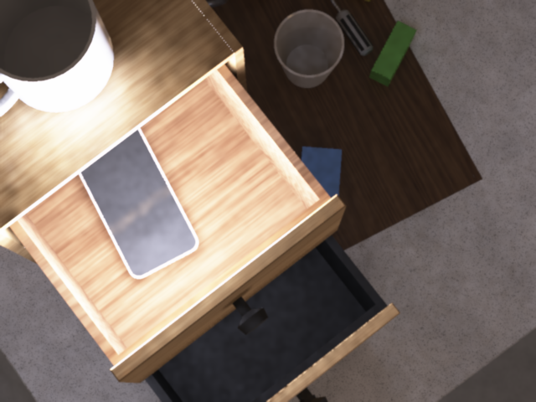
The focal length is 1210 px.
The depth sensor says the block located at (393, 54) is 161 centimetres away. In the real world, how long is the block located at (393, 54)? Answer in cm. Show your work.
Distance ≈ 161.0 cm (as stated)
Edges: (377, 81), (407, 25)
Span in the image = √((407 - 377)² + (81 - 25)²) = 64 px
Physical span = distance × span in the image / focal length = 161.0 × 64 / 1210 = 8.5 cm
